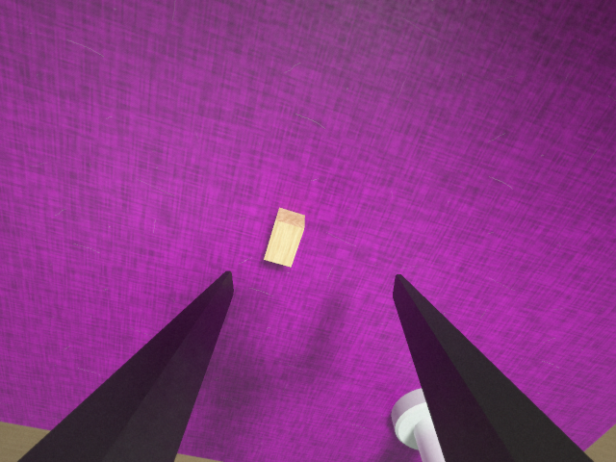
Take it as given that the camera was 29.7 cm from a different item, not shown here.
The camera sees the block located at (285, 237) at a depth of 22.5 cm.
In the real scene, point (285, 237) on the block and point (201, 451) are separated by 35.8 cm, point to point.
